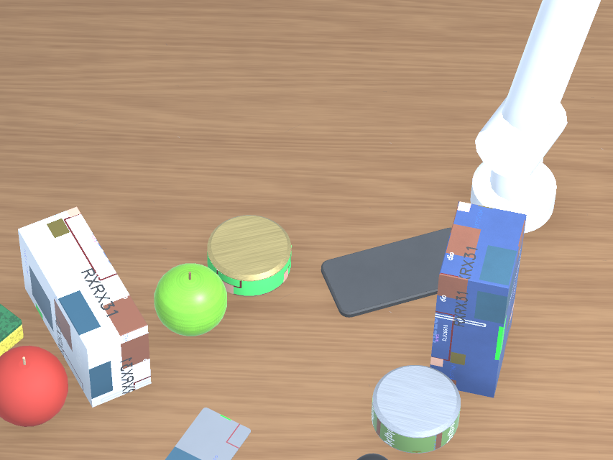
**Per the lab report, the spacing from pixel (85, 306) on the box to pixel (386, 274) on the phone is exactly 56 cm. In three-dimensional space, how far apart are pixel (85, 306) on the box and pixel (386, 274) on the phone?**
That's given as 56 cm.

